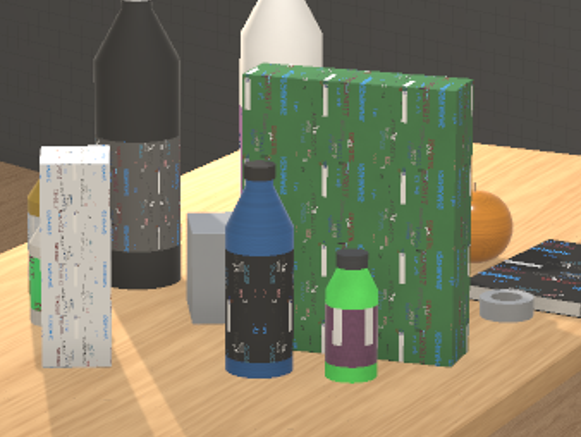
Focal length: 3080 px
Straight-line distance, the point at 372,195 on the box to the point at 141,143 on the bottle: 0.3 meters.
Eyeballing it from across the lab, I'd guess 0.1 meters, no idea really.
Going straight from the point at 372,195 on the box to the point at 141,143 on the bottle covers 0.3 meters.
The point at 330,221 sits 2.9 meters from the camera.
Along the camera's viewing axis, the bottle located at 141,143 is 3.1 meters out.
